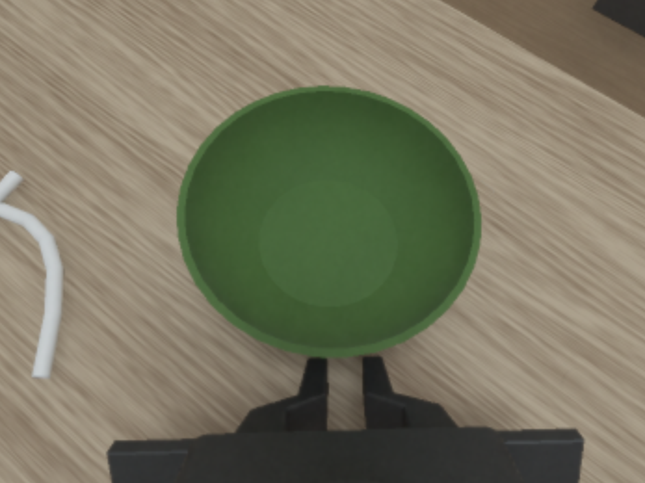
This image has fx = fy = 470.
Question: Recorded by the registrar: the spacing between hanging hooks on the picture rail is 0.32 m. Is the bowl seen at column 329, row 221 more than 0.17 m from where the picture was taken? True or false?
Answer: True

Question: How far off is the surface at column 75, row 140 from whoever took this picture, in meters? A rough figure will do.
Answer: Roughly 0.24 m from the viewpoint.

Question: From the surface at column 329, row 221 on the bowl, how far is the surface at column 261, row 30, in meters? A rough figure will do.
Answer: 0.13 m

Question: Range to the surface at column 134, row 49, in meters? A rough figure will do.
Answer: It's about 0.26 m away.

